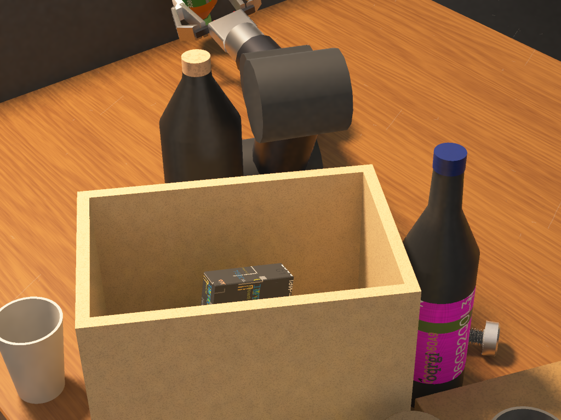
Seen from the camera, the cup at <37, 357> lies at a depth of 1060 mm.
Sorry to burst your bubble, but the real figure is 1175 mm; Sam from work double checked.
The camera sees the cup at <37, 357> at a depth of 1175 mm.
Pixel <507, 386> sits 1186 mm from the camera.
